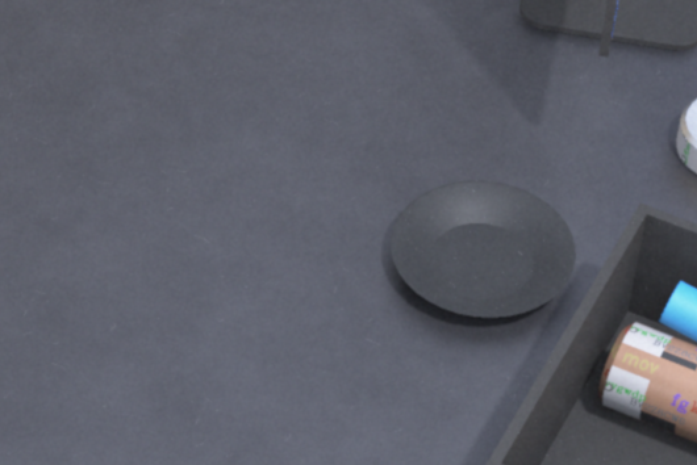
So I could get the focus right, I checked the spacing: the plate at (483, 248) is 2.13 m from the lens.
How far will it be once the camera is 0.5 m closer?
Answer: It works out to 1.63 m.
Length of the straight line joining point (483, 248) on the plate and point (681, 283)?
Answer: As the crow flies, point (483, 248) on the plate to point (681, 283) is 0.21 m.
